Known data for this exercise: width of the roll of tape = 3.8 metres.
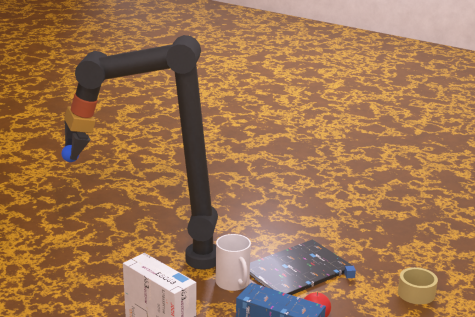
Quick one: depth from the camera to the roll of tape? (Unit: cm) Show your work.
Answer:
3.8 metres can't be right, so I'll go by the picture.
Physical size ≈ 8.9 cm
Edge pixels: (399, 282), (436, 288)
Apparent size = sqrt((436 - 399)^2 + (288 - 282)^2) = 37 px
Focal length ≈ 800 px
Distance = focal length * physical size / apparent size = 800 * 8.9 / 37 = 192.4 cm
